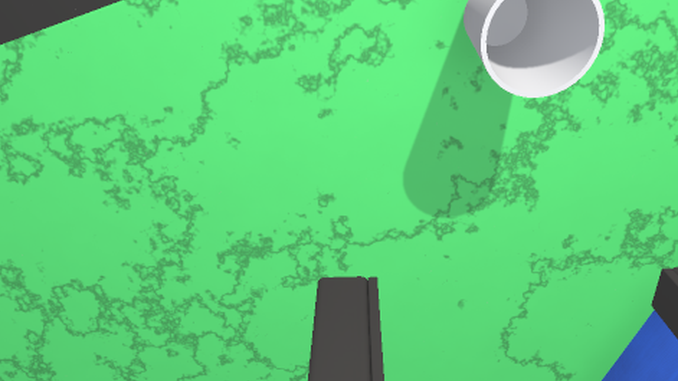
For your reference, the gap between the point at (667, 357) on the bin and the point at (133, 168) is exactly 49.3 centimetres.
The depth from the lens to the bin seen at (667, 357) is 44.5 centimetres.
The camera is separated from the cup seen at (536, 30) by 33.5 centimetres.
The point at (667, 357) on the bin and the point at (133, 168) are 49.3 centimetres apart.
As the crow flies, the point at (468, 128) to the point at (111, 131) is 28.1 centimetres.
